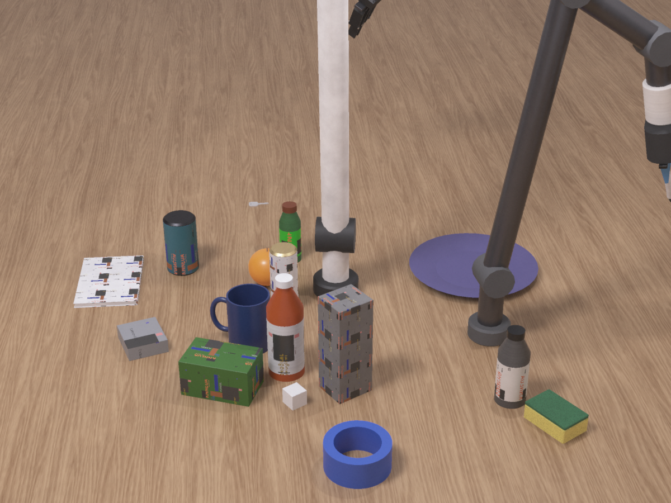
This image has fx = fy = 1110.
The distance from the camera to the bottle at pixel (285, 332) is 1.9m.
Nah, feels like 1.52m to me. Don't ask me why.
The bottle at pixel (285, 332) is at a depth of 1.9m.
